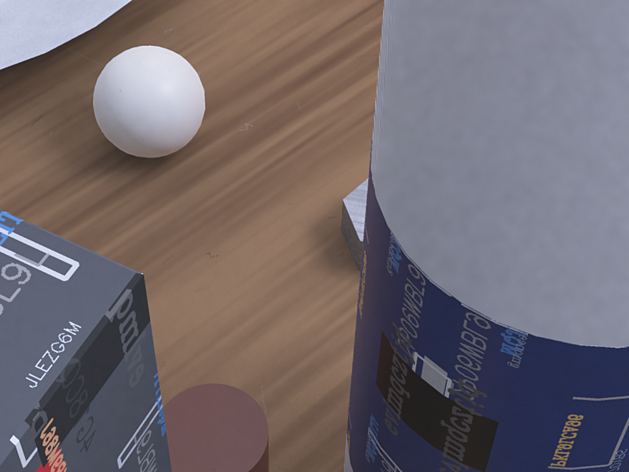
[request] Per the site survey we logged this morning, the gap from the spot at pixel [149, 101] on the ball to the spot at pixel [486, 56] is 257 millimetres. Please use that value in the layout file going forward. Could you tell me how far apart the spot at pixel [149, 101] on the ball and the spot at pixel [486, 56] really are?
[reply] 257 millimetres.
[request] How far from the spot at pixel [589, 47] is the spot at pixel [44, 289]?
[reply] 87 millimetres.
